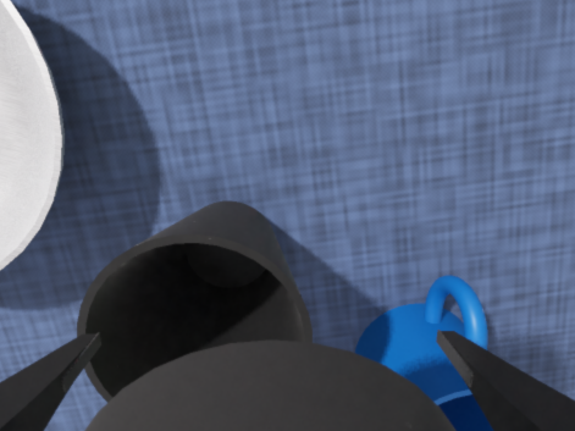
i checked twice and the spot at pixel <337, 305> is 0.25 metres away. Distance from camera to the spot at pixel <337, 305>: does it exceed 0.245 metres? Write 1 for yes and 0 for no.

1

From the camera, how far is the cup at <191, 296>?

0.216 metres

